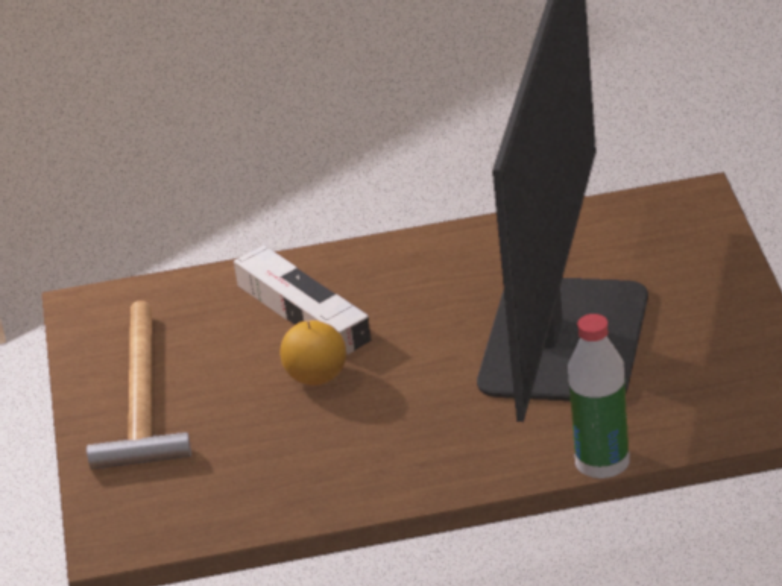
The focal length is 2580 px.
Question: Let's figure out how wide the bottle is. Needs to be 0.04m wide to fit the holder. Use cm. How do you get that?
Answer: Depth ~ 268.5 cm
Edge pixels: (571, 398), (624, 394)
Apparent size = sqrt((624 - 571)**2 + (398 - 394)**2) = 53 px
True size = depth * apparent size / focal length = 268.5 * 53 / 2580 = 5.5 cm
